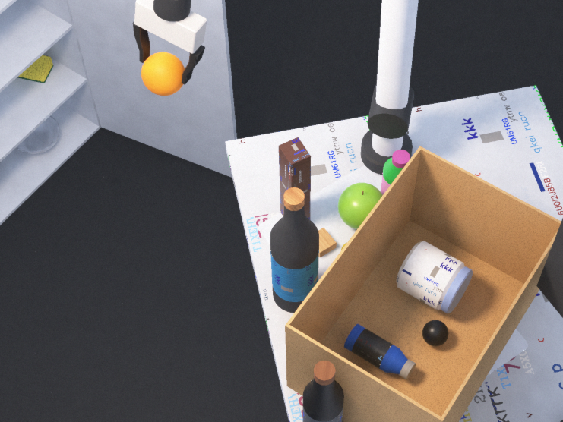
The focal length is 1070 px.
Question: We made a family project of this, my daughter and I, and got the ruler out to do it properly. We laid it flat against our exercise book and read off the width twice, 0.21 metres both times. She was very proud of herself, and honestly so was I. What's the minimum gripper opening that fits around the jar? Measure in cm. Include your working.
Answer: Distance ≈ 174.3 cm
Opposite edges: (404, 260), (463, 293)
Apparent span = √((463 − 404)² + (293 − 260)²) = 68 px
True span = distance × apparent span / focal length = 174.3 × 68 / 1070 = 11.1 cm
